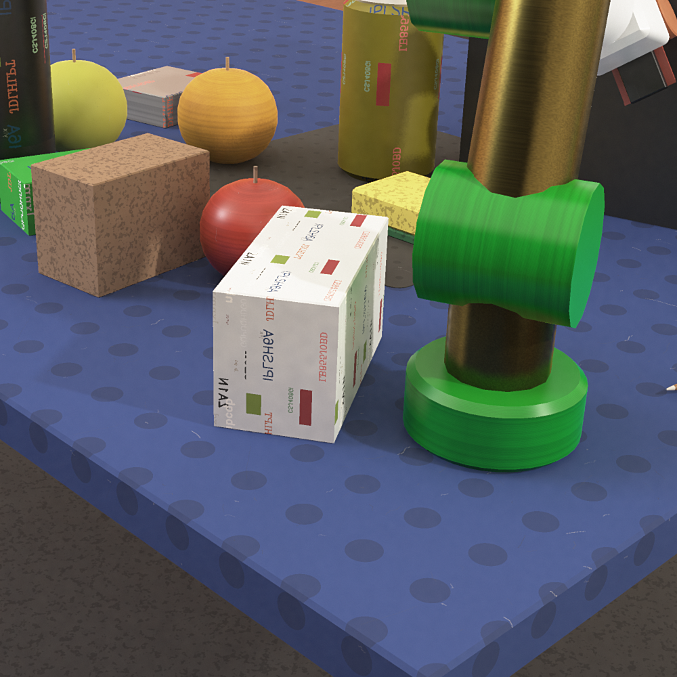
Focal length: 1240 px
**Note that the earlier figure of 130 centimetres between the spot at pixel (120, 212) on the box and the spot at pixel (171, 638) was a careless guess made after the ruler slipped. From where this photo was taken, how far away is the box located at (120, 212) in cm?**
73.5cm

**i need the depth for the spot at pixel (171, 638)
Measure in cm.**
152.2cm

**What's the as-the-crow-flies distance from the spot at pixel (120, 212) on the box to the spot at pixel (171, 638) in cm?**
90.6cm

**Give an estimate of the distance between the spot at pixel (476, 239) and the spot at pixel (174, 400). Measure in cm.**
18.4cm

